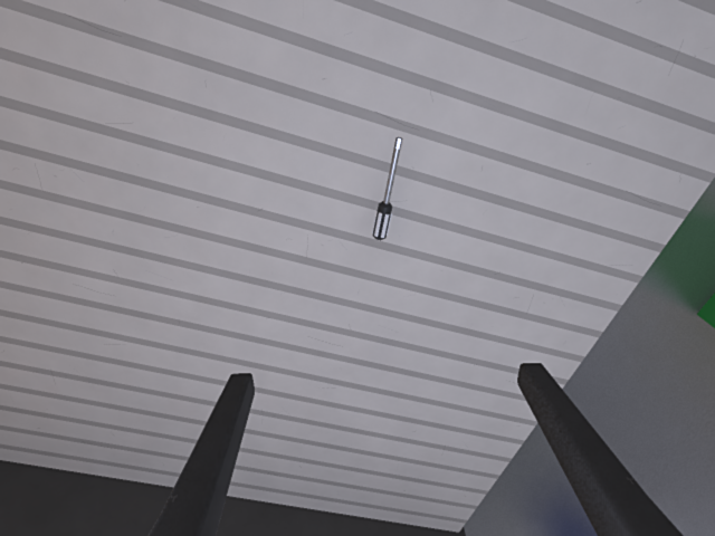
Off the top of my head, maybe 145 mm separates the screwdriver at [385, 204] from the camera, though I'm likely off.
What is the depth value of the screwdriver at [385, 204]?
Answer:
415 mm
